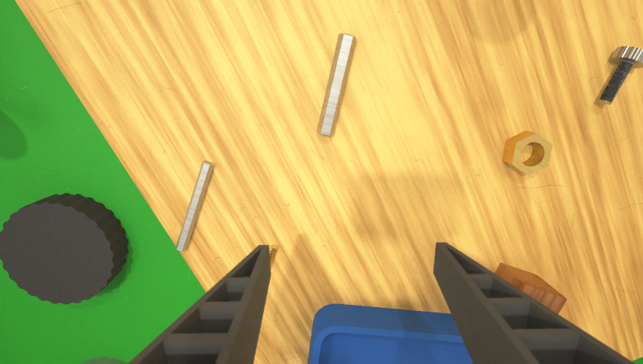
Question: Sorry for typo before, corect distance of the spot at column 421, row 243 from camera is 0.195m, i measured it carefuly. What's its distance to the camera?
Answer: 0.195m.

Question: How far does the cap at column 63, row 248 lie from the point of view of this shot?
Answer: About 0.173m.

